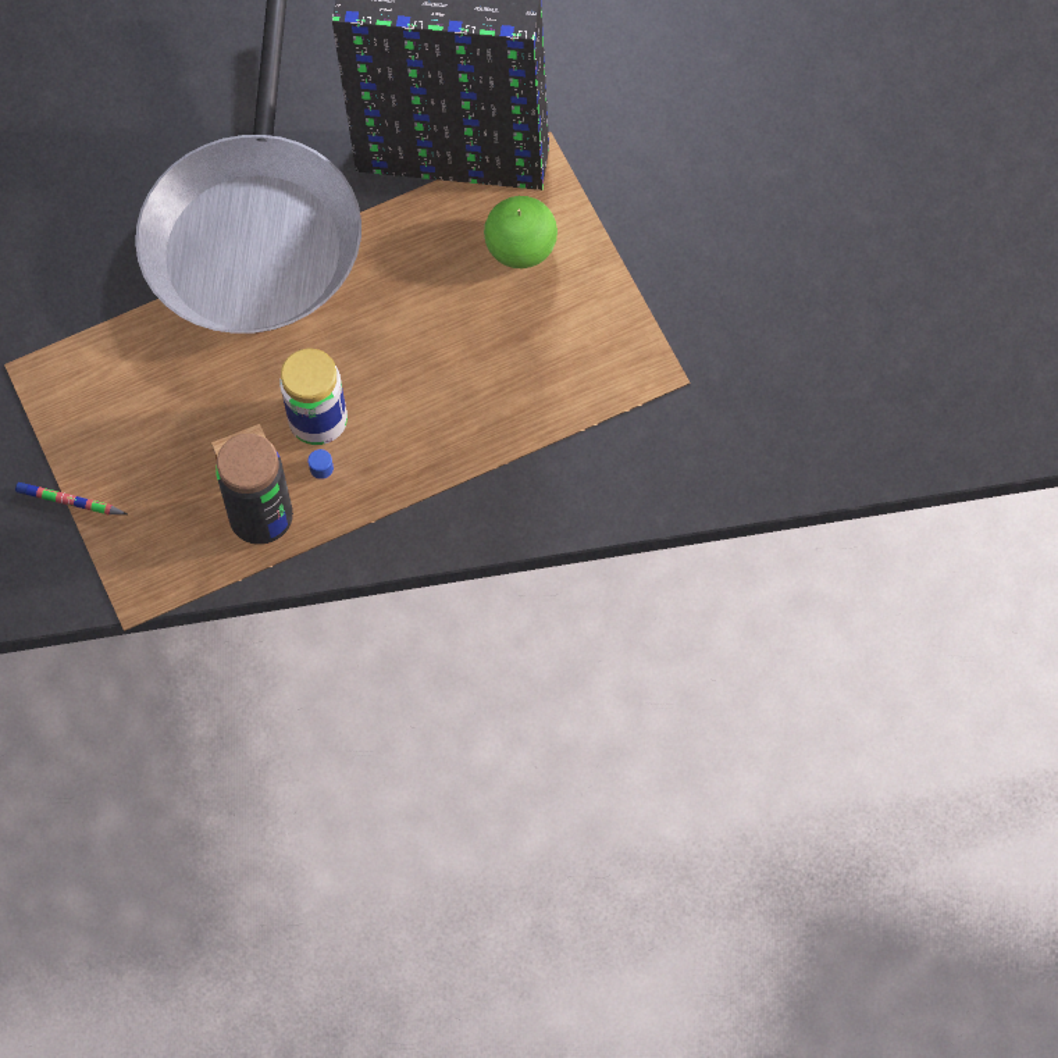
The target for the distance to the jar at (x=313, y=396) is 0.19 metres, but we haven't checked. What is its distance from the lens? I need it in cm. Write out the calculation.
Actual span: about 6.0 cm
Endpoints: (283, 402), (342, 391)
Span in pixels = sqrt((342 - 283)^2 + (402 - 391)^2) = 60 px
Focal length: about 3310 px
Distance from the camera = focal length * actual span / span in pixels = 3310 * 6.0 / 60 = 331.0 cm
